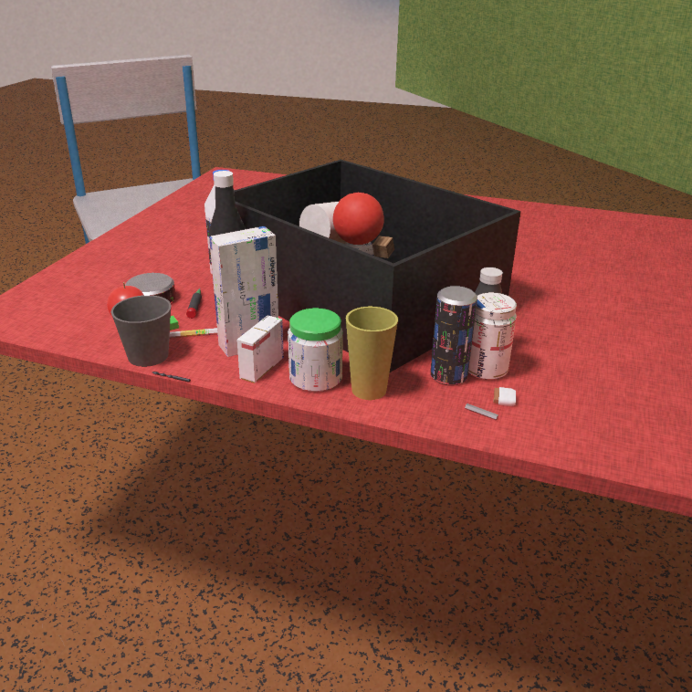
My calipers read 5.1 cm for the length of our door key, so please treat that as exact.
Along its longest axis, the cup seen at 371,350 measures 12.6 cm.
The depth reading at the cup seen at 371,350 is 93.2 cm.
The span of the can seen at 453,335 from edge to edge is 5.1 cm.
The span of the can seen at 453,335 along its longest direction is 13.9 cm.
